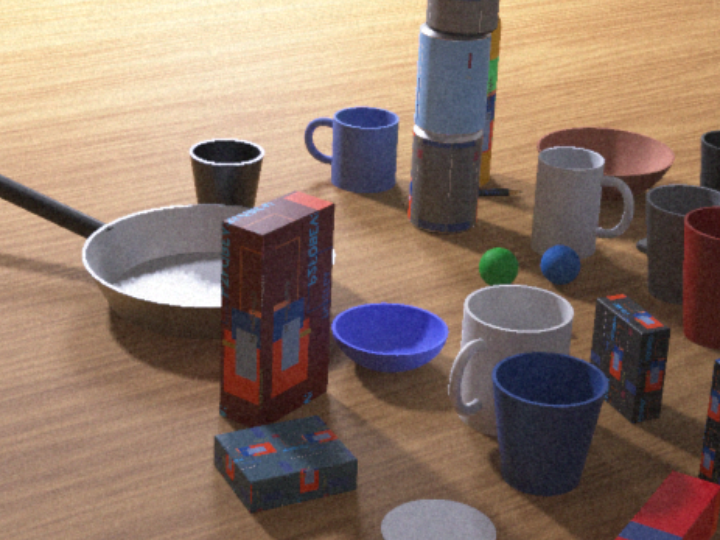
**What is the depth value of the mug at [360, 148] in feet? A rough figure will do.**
About 6 feet.

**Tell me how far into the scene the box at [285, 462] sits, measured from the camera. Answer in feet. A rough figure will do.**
About 4 feet.

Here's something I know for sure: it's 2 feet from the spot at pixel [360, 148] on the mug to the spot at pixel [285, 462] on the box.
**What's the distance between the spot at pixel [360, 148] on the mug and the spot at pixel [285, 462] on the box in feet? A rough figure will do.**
2 feet.

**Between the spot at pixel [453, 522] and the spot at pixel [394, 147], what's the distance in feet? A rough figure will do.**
About 2 feet.

